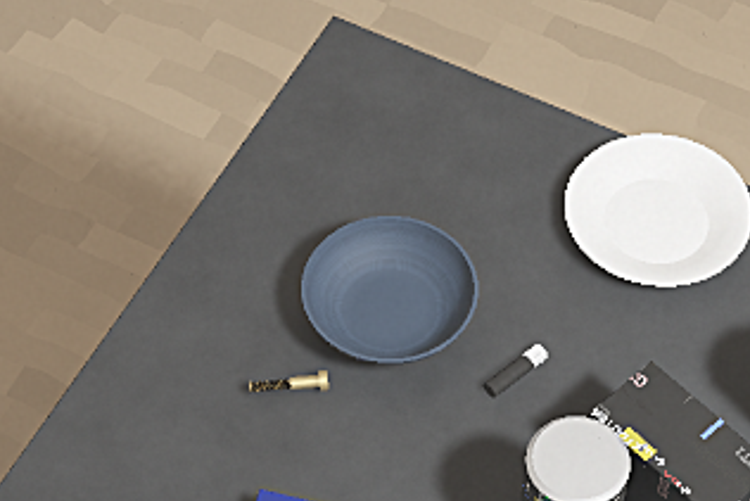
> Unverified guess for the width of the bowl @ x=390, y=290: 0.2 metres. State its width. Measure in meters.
0.14 metres
